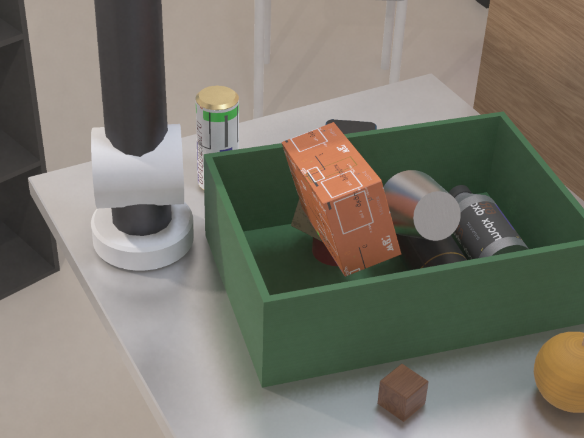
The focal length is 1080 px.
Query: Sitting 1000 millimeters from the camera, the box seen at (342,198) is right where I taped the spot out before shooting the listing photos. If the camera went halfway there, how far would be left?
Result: 500 millimeters.
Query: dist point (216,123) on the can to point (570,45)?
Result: ~495 millimeters.
